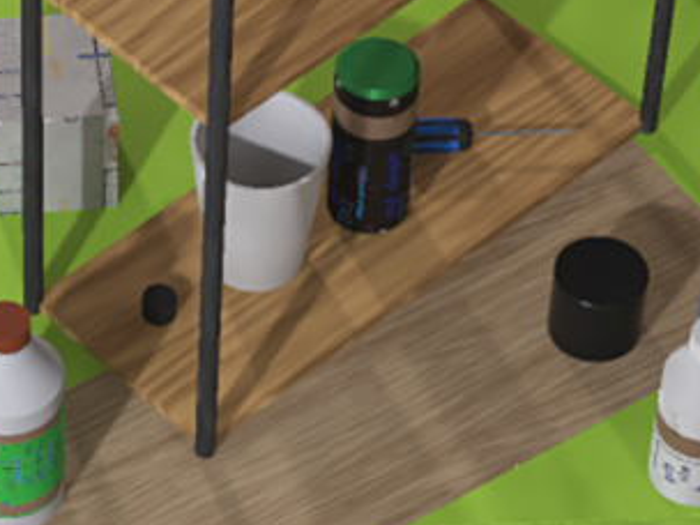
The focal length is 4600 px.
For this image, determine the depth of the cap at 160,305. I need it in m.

2.86 metres

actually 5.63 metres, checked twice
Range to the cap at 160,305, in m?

5.63 metres

